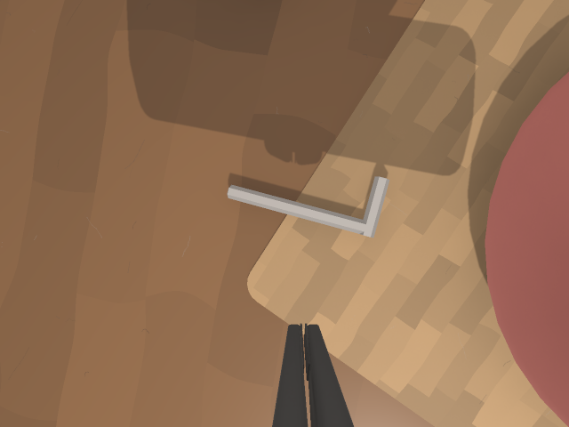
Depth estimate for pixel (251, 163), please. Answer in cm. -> About 20.3 centimeters from the camera.
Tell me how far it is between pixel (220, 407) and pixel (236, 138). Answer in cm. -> That's roughly 14.8 centimeters.
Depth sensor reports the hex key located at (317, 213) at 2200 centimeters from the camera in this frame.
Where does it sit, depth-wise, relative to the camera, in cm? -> 2200 centimeters can't be right. It looks like about 19.1 centimeters.
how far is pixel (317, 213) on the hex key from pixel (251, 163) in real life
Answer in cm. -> The distance is about 4.6 centimeters.
